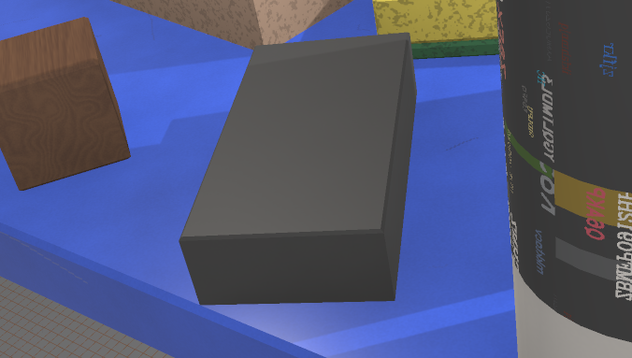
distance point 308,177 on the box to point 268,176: 0.011 meters
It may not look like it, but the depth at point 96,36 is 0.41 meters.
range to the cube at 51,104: 0.303 meters
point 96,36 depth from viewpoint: 0.41 meters
